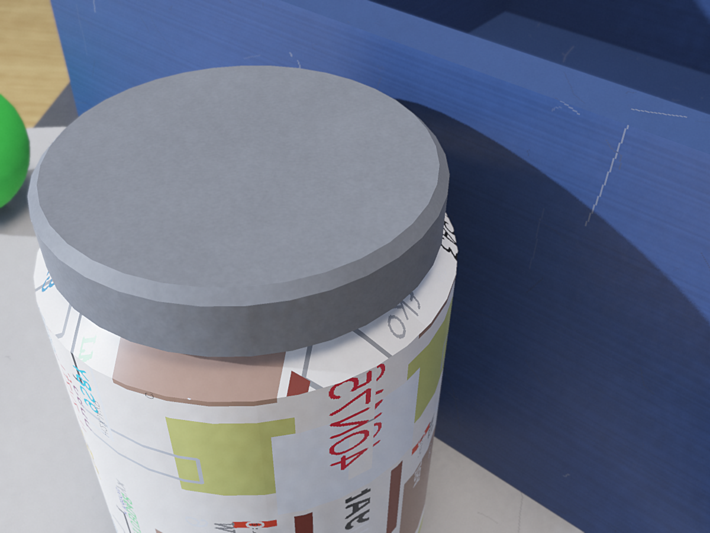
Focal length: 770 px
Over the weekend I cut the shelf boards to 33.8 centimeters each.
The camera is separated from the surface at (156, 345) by 12.3 centimeters.
